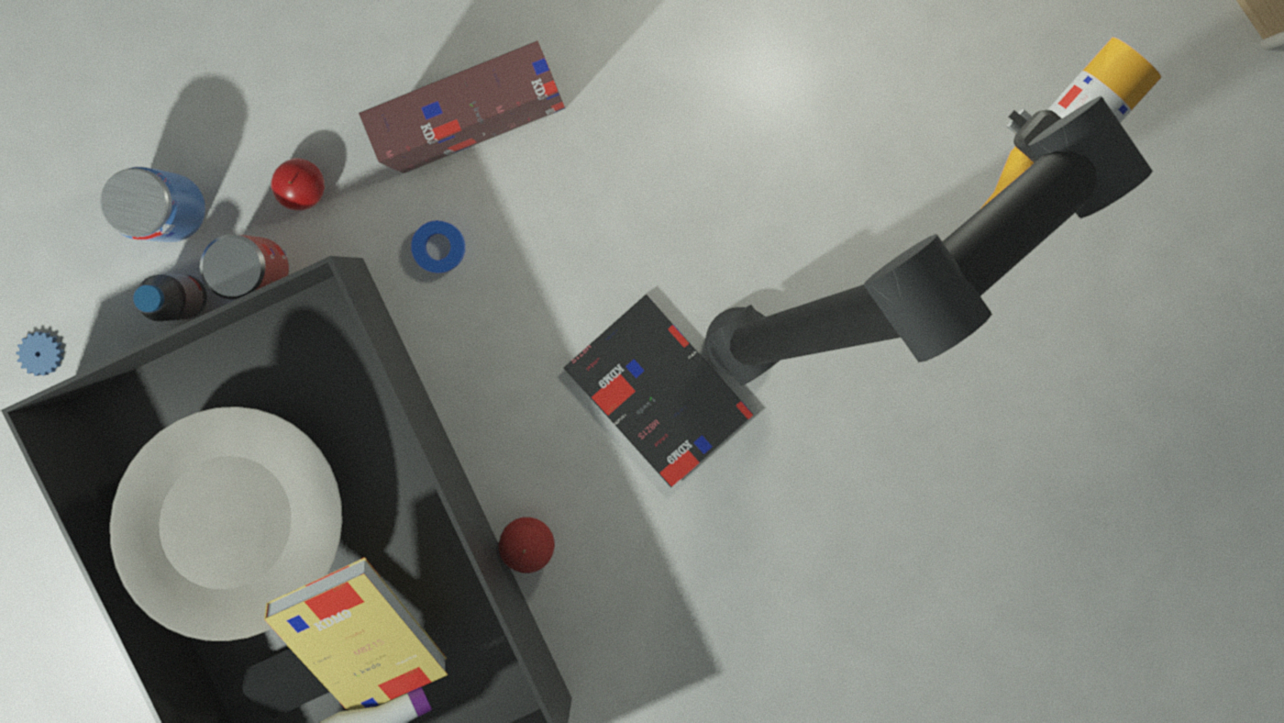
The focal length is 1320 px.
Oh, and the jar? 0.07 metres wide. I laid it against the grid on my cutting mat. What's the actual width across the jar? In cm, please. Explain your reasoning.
Real size = 7.0 cm (from the question)
Answer: 7.0 cm
